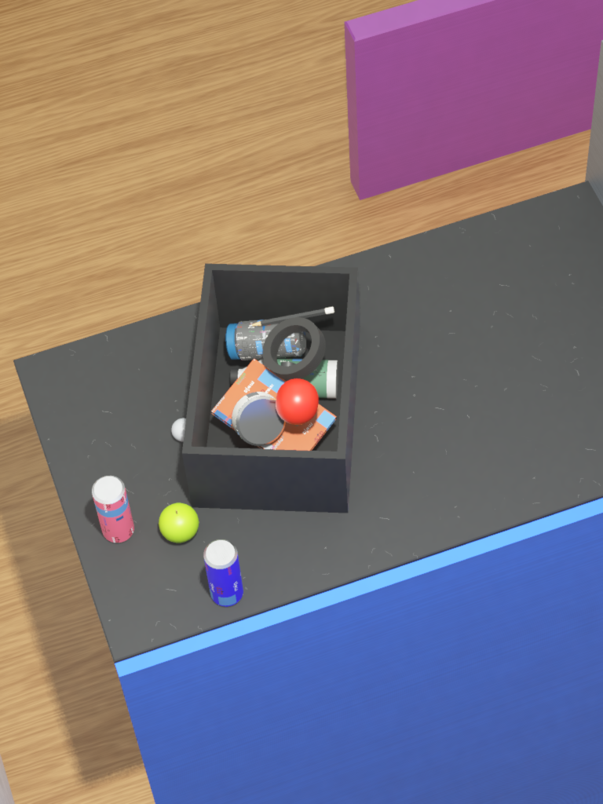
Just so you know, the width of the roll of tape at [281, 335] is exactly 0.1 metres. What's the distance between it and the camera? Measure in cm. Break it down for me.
Actual span ≈ 10.0 cm (your figure)
Opposite edges: (272, 371), (316, 326)
Apparent span = √((316 − 272)² + (371 − 326)²) = 63 px
Focal length ≈ 1940 px
Depth = focal length × actual span / apparent span = 1940 × 10.0 / 63 = 307.9 cm
